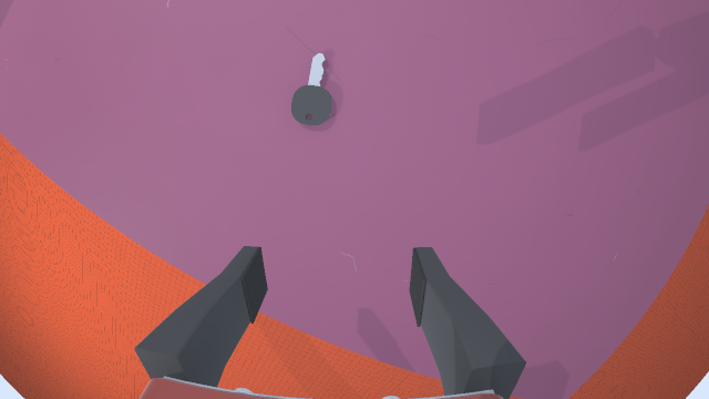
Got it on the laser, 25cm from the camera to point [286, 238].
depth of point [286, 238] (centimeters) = 25
